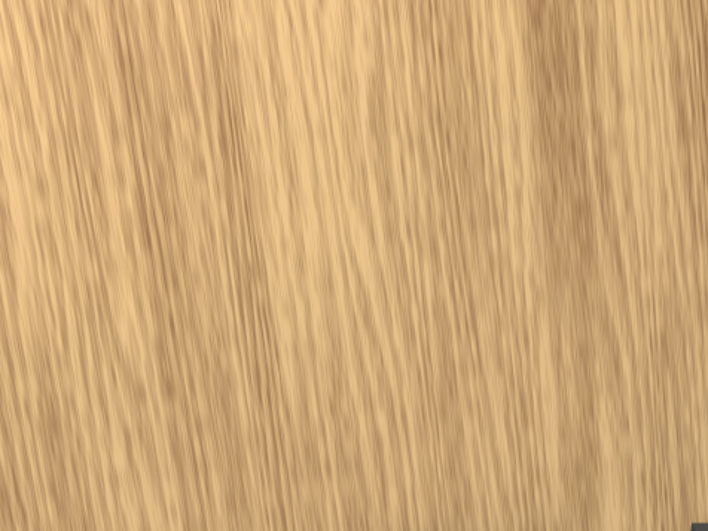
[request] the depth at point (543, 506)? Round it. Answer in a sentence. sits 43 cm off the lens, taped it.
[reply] Measured from the camera, point (543, 506) is 43 cm away.
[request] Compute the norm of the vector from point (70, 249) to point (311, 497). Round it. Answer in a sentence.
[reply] In the real scene, point (70, 249) and point (311, 497) are separated by 16 cm, point to point.
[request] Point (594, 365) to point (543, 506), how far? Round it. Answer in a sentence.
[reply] Going straight from point (594, 365) to point (543, 506) covers 7 cm.
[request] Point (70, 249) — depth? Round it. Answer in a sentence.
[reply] The z-distance from the camera to point (70, 249) is 40 cm.
